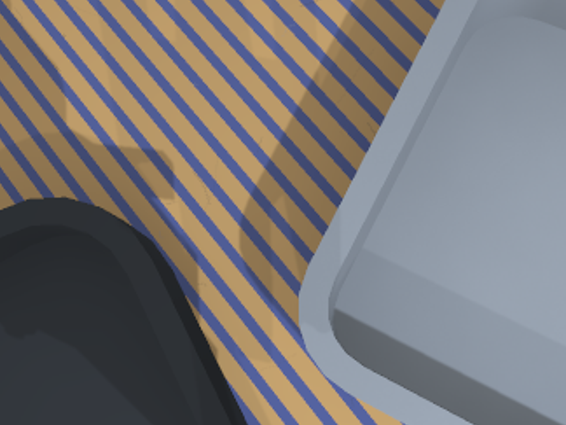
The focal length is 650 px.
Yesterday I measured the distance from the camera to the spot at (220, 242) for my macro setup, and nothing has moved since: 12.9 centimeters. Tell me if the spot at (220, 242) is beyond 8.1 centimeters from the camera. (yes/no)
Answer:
yes
